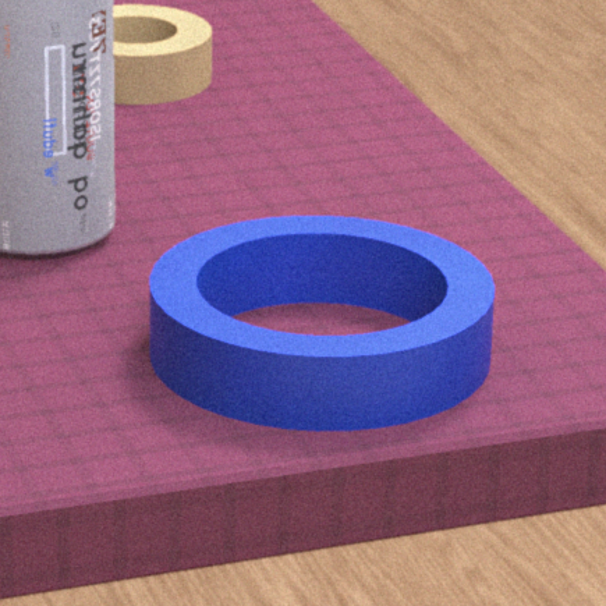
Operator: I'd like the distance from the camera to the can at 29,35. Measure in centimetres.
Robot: The depth of the can at 29,35 is 92 centimeters.
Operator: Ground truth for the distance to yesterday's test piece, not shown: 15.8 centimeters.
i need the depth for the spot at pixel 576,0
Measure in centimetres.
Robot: The scene depth at the spot at pixel 576,0 is 341.2 centimeters.
